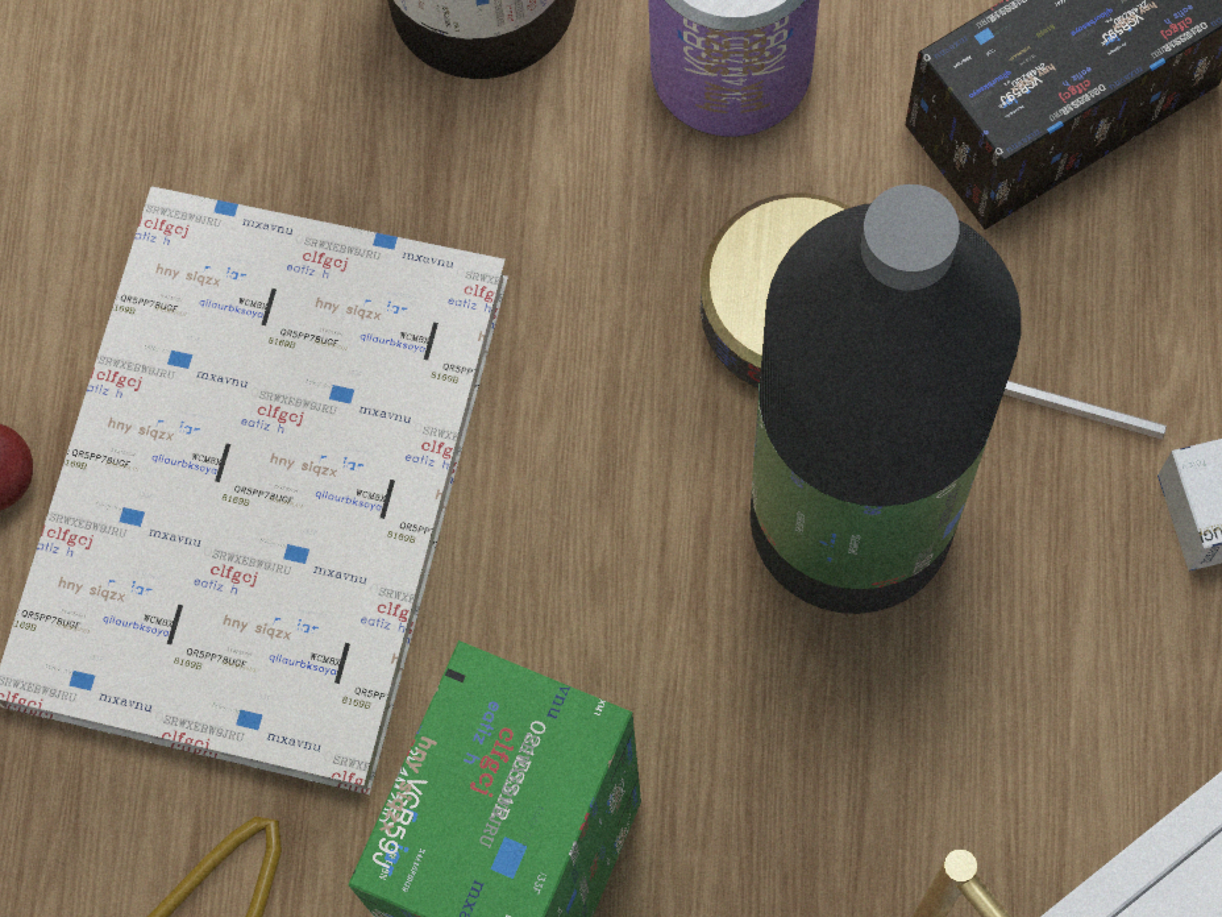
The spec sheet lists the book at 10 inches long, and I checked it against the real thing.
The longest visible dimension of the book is 10 inches.
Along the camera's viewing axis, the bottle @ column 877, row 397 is 35.1 inches out.
